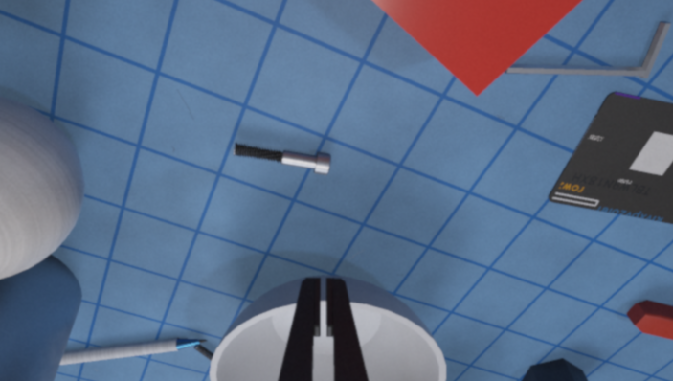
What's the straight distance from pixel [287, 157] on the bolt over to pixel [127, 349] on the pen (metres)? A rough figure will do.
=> 0.16
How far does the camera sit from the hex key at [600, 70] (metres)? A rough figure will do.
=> 0.18
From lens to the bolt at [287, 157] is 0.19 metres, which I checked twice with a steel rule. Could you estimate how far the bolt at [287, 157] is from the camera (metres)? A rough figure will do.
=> 0.19
